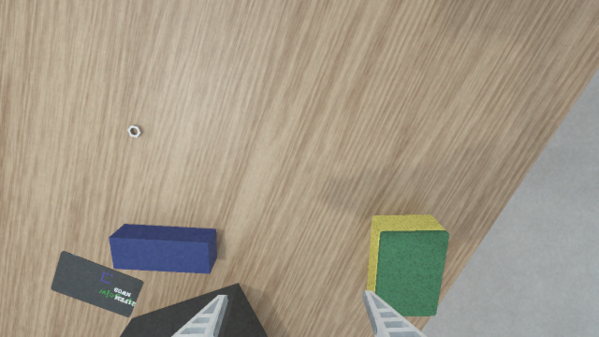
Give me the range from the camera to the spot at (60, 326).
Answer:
32.6 cm
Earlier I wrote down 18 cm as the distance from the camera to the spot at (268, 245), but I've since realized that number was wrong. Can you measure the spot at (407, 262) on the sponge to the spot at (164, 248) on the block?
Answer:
21.9 cm
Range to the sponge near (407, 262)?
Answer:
25.8 cm
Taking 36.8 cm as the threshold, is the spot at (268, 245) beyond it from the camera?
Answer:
No
